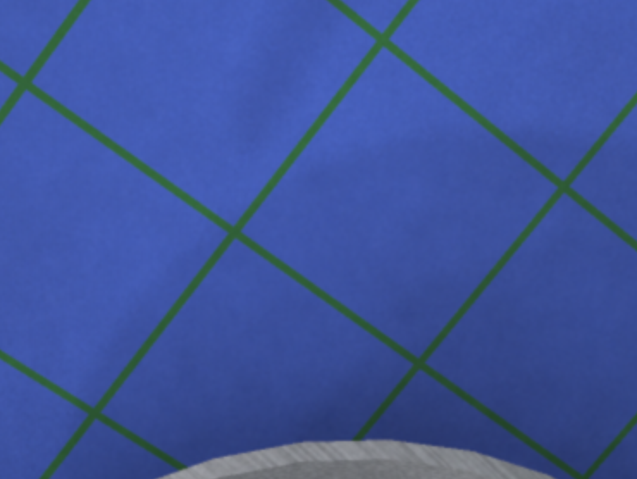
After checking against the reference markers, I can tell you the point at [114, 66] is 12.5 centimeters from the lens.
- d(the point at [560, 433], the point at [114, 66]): 8.5 centimeters
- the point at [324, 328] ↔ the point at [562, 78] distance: 4.9 centimeters
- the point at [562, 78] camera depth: 12.8 centimeters
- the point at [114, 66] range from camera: 12.5 centimeters
